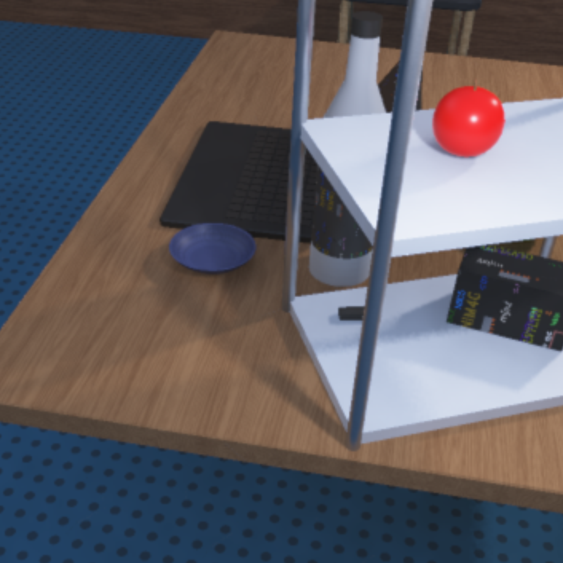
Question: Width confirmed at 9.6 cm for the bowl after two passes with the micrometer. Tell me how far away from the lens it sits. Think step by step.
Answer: True span = 9.6 cm (given)
Opposite edges: (169, 248), (254, 248)
Apparent span = 254 - 169 = 85 px
Focal length ~ 780 px
Distance = focal length * true span / apparent span = 780 * 9.6 / 85 = 88.1 cm
